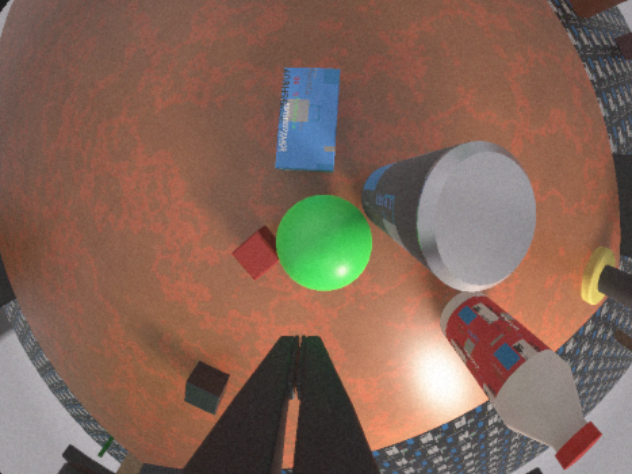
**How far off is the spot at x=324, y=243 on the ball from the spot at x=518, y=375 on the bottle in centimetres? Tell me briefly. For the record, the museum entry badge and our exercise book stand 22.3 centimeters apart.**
15.3 cm or so.

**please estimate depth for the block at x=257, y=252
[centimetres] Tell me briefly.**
Maybe 18.2 cm.

